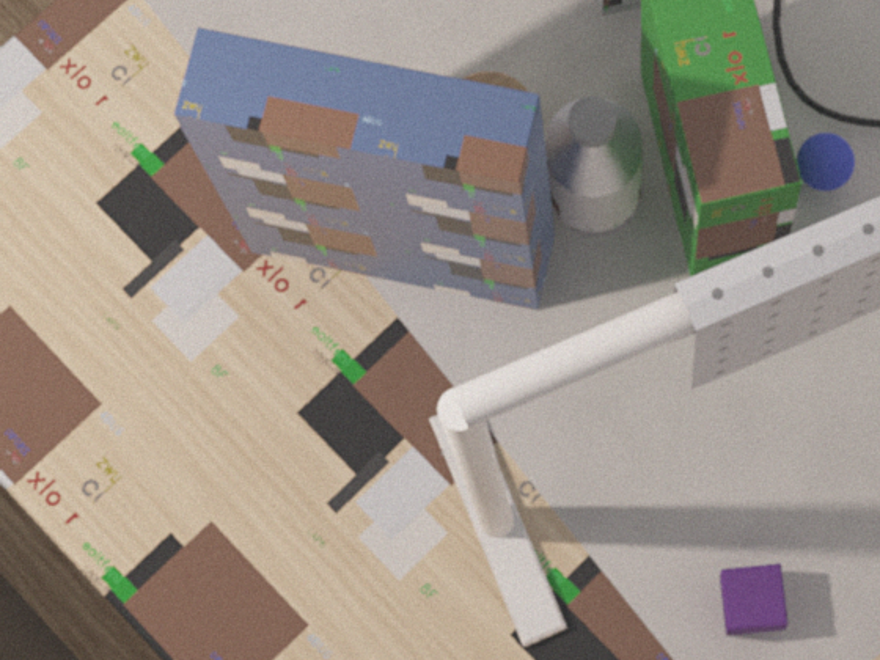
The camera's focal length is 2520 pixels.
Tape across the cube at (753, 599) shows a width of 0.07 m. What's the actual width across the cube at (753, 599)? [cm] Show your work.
Real size ≈ 7.0 cm (as stated)
Answer: 7.0 cm
